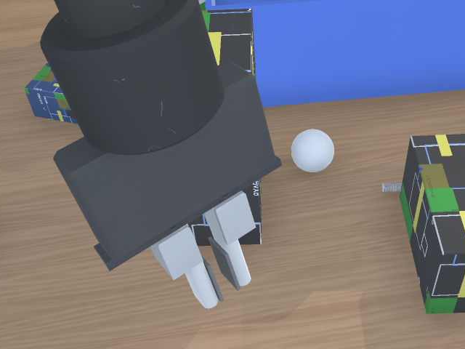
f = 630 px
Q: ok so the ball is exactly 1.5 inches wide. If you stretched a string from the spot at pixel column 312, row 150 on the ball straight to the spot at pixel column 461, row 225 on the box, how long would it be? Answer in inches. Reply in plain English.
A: Taking depth into account, the spot at pixel column 312, row 150 on the ball and the spot at pixel column 461, row 225 on the box are 6.4 inches apart.
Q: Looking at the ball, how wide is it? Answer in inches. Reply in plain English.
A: The span of the ball from edge to edge is 1.5 inches.
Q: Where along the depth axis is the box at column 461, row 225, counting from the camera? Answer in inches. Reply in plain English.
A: The camera is separated from the box at column 461, row 225 by 17.6 inches.
